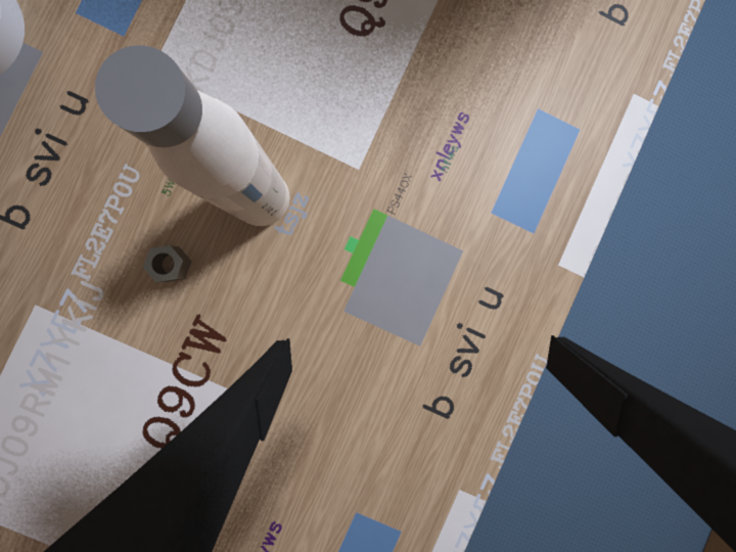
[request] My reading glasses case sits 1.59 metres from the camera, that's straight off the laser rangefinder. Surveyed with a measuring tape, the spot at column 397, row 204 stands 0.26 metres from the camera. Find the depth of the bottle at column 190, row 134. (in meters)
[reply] 0.121 m.
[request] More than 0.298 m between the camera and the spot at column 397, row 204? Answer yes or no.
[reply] No.
